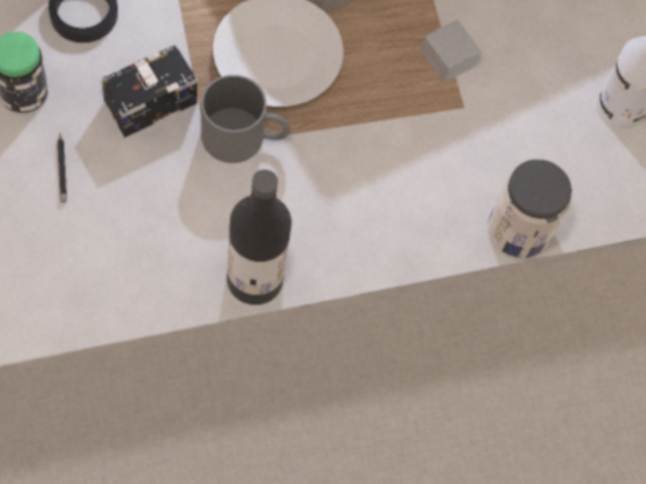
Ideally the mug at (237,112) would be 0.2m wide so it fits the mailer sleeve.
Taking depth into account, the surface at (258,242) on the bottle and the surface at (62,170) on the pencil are 0.37m apart.
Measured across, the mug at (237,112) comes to 0.11m.
